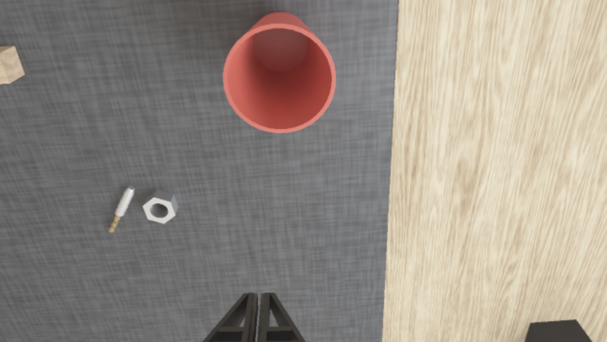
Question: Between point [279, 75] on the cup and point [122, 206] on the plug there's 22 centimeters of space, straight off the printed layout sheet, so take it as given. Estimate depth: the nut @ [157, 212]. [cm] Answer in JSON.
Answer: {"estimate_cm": 46.5}

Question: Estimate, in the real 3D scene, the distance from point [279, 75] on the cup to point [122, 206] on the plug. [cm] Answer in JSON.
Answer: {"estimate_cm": 22}

